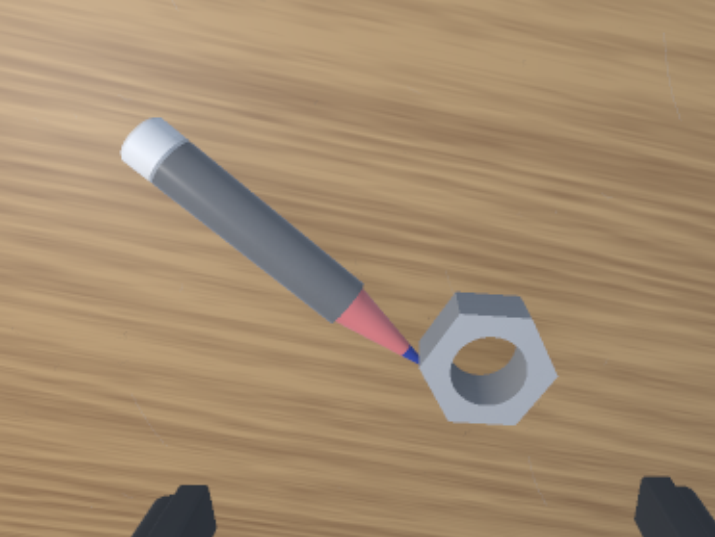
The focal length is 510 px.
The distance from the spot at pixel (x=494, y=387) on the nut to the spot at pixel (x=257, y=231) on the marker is 9.2 centimetres.
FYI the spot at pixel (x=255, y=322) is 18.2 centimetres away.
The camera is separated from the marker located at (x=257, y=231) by 15.5 centimetres.
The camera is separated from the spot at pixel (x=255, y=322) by 18.2 centimetres.
